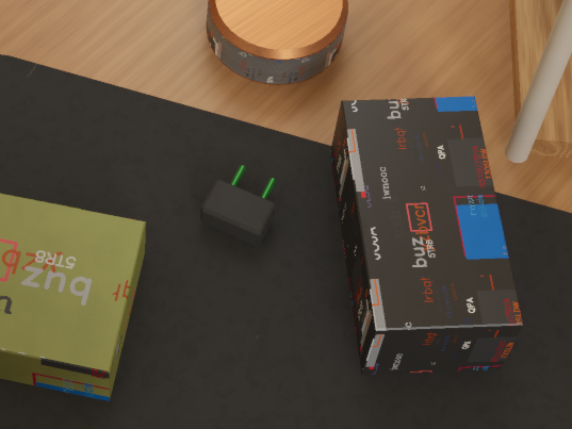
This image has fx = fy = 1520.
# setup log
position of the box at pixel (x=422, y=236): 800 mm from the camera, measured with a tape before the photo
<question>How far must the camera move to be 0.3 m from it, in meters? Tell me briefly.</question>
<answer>That comes to 0.5 m.</answer>
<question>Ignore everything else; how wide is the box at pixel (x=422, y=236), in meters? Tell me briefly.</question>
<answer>For the box at pixel (x=422, y=236), the width is 0.085 m.</answer>
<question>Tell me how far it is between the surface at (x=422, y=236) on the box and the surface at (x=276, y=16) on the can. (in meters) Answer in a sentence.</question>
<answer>The vector from the surface at (x=422, y=236) on the box to the surface at (x=276, y=16) on the can has a length of 0.176 m.</answer>
